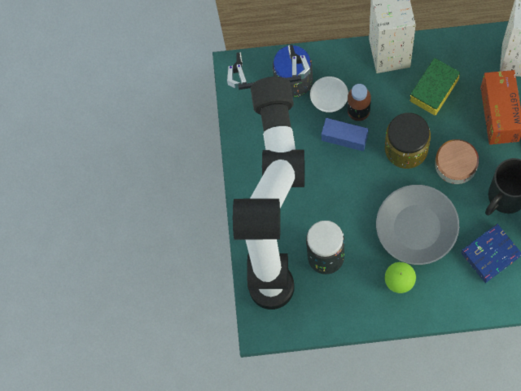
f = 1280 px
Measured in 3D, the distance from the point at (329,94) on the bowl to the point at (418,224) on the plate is 0.33 m.
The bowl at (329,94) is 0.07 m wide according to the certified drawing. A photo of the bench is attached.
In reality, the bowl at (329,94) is 0.07 m wide.
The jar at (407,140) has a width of 0.08 m.
